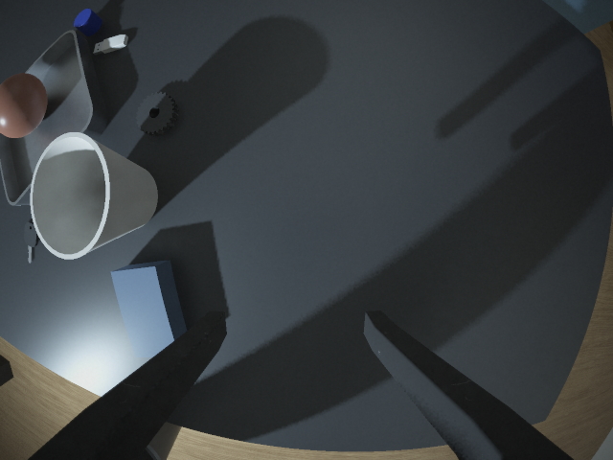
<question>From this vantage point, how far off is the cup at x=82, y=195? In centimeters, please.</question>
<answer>17.3 cm</answer>
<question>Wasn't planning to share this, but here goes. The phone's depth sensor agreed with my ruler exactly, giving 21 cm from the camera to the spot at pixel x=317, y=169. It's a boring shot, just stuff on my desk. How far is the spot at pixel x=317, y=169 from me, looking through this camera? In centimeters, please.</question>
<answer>21 cm</answer>
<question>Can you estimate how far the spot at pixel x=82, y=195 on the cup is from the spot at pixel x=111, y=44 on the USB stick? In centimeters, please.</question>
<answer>15.1 cm</answer>
